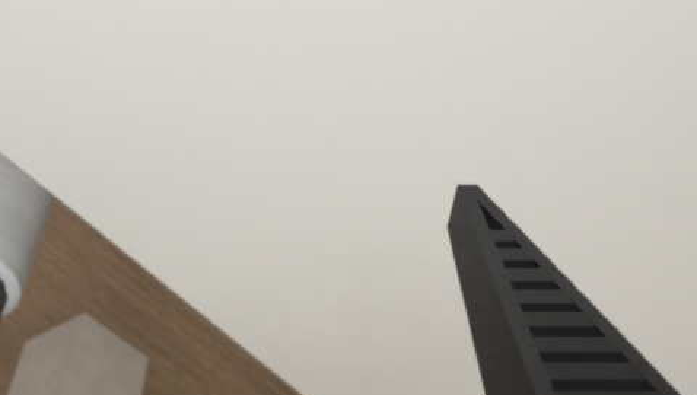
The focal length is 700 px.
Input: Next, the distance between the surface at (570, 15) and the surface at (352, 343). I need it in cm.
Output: Approx. 32.4 centimeters
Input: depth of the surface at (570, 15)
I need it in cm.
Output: Approx. 40.2 centimeters
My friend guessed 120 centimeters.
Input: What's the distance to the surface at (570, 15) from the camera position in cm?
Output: Approx. 40.2 centimeters
